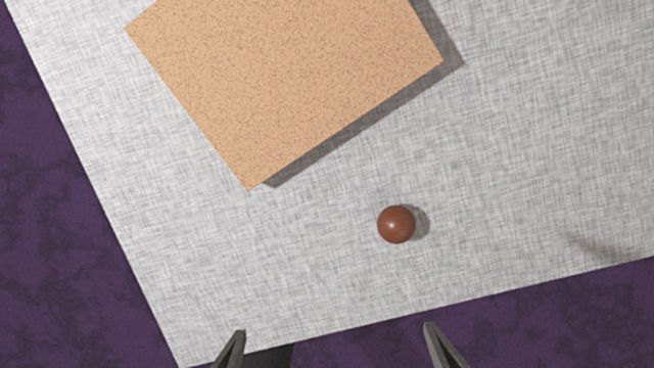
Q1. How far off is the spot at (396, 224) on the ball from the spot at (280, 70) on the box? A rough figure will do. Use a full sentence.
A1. The direct distance between the spot at (280, 70) on the box and the spot at (396, 224) on the ball works out to 18 centimetres.

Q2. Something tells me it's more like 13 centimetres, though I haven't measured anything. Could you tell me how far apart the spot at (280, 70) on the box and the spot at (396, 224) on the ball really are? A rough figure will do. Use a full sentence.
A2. From the spot at (280, 70) on the box to the spot at (396, 224) on the ball it is 18 centimetres.

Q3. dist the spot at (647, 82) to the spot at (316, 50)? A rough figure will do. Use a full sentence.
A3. The 3D distance between the spot at (647, 82) and the spot at (316, 50) comes to 31 centimetres.

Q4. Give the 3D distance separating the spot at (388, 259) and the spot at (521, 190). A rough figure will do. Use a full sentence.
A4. From the spot at (388, 259) to the spot at (521, 190) it is 15 centimetres.

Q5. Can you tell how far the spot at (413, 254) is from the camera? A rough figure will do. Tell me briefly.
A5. The camera depth at the spot at (413, 254) is 50 centimetres.

